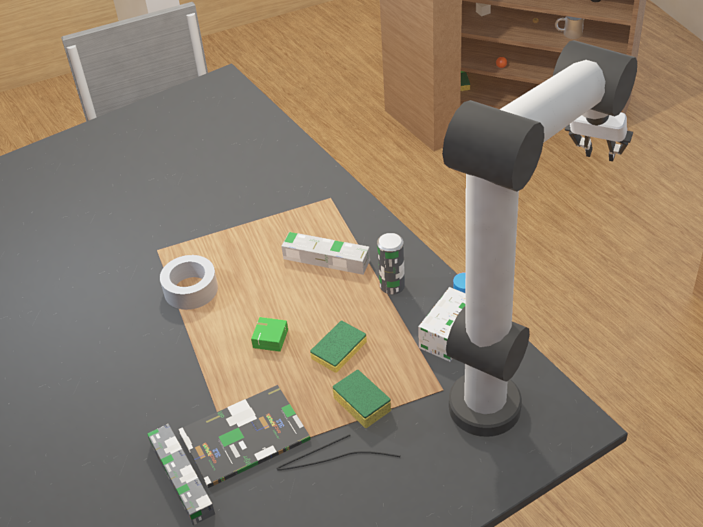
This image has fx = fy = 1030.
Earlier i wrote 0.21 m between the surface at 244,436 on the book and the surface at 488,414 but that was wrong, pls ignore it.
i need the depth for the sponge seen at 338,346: 2.03 m
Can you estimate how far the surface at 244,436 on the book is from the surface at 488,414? 0.45 m
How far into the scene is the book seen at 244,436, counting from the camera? 1.9 m
